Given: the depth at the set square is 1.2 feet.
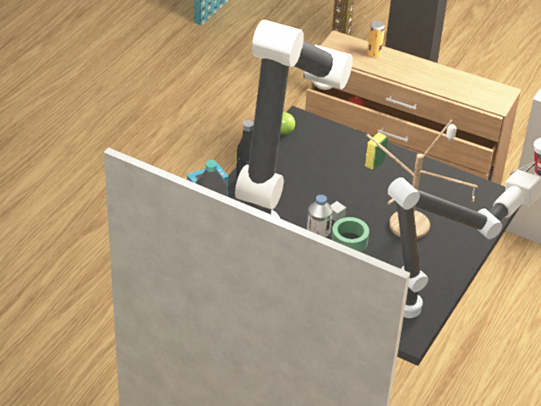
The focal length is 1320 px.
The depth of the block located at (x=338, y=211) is 12 feet.
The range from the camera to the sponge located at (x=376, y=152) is 12 feet.
